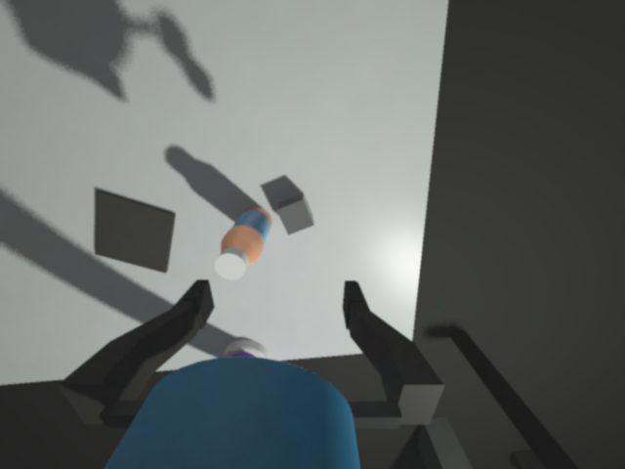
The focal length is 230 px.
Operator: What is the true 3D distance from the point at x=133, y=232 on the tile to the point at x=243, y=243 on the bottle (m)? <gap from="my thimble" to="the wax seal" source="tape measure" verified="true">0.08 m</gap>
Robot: 0.22
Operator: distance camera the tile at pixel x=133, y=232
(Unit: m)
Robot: 0.35
